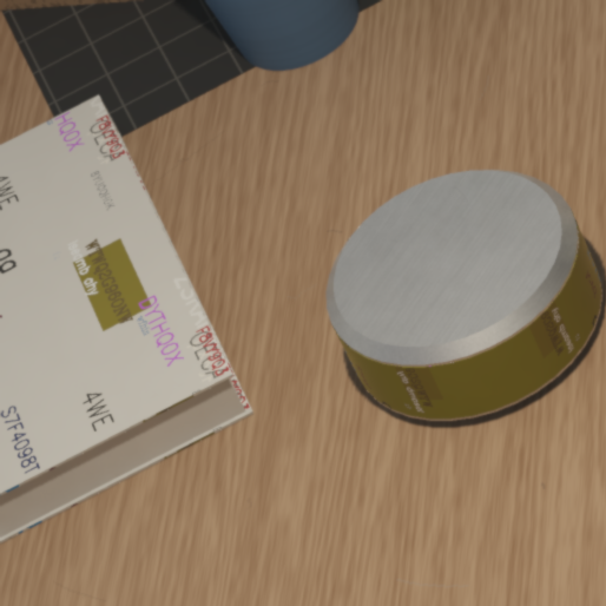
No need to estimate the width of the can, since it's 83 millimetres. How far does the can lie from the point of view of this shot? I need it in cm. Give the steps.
Physical size ≈ 8.3 cm (as stated)
Opposite edges: (343, 346), (585, 243)
Apparent size = √((585 − 343)² + (346 − 243)²) = 263 px
Focal length ≈ 3600 px
Distance = focal length × physical size / apparent size = 3600 × 8.3 / 263 = 113.6 cm
